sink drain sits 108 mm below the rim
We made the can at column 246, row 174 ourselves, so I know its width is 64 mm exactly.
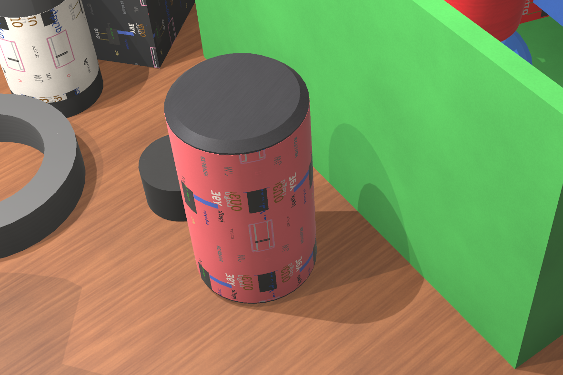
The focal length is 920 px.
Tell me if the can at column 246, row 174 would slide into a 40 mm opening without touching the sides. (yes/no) no
